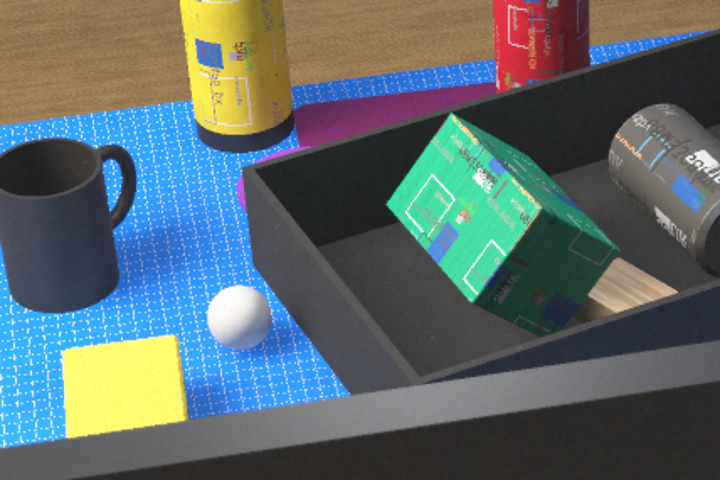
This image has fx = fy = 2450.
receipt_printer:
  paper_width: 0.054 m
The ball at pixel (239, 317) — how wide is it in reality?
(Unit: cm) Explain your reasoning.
Distance from the camera ≈ 150.6 cm
Endpoints: (217, 296), (261, 340)
Size in the image = sqrt((261 - 217)^2 + (340 - 296)^2) = 62 px
Physical size = distance from the camera * size in the image / focal length = 150.6 * 62 / 2450 = 3.8 cm
